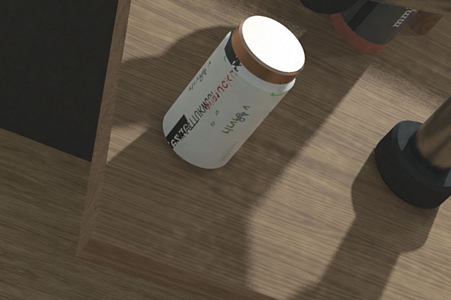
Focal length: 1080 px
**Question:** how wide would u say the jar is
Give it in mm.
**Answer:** 62 mm

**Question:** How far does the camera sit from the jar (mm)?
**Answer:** 808 mm

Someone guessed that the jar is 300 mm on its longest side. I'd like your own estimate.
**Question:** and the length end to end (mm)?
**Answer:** 133 mm

